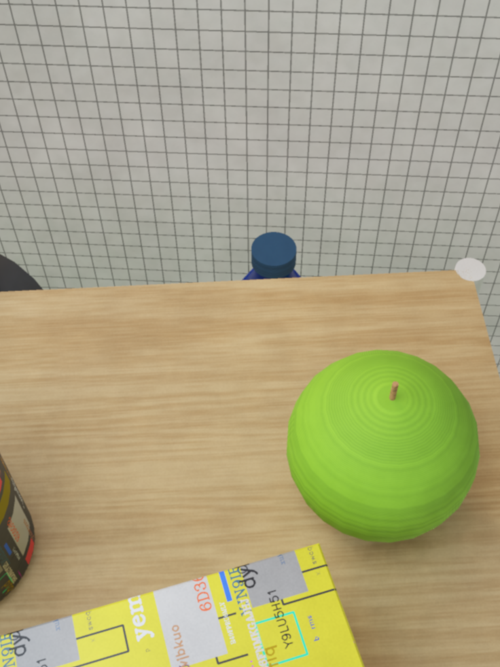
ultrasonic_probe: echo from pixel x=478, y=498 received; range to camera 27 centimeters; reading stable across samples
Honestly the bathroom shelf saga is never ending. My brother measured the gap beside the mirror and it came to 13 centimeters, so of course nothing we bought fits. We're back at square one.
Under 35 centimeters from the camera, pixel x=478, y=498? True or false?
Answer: true
